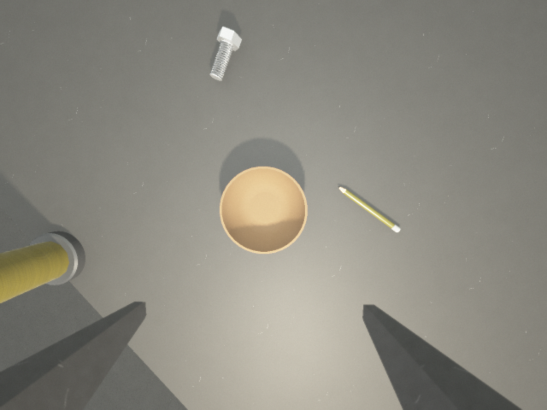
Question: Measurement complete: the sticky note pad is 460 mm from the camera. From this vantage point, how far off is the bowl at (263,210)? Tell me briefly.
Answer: Close to 421 mm.

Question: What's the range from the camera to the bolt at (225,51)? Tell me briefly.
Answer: 383 mm or so.

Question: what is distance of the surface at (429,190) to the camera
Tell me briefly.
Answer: About 410 mm.

